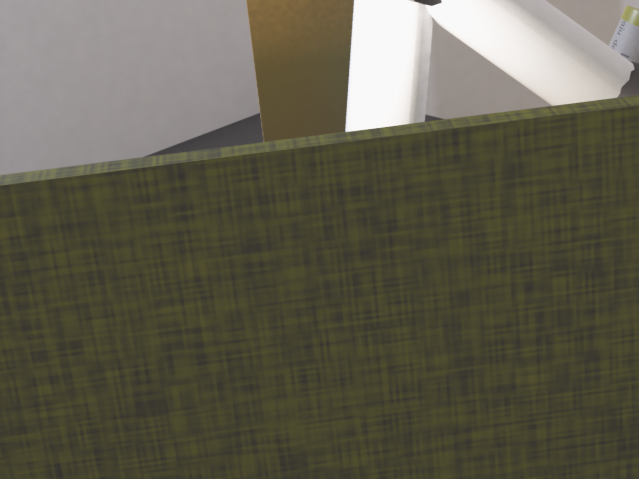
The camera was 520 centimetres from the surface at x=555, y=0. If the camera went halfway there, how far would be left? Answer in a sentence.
That would be 260 centimetres.

